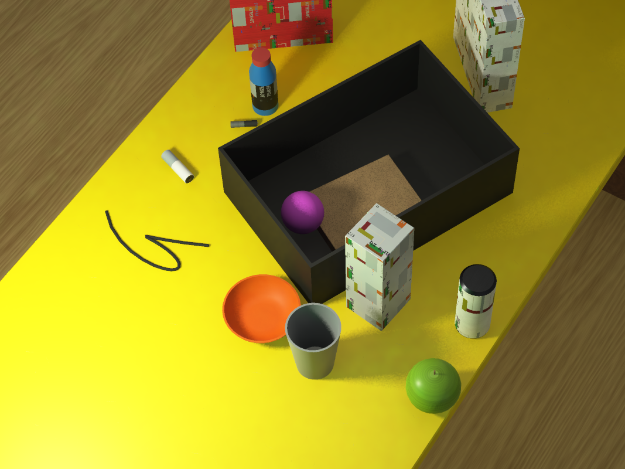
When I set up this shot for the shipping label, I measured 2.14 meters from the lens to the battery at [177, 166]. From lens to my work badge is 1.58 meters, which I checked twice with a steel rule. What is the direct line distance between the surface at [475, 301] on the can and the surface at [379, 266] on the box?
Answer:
0.14 meters
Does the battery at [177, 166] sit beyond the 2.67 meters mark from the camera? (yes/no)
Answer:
no
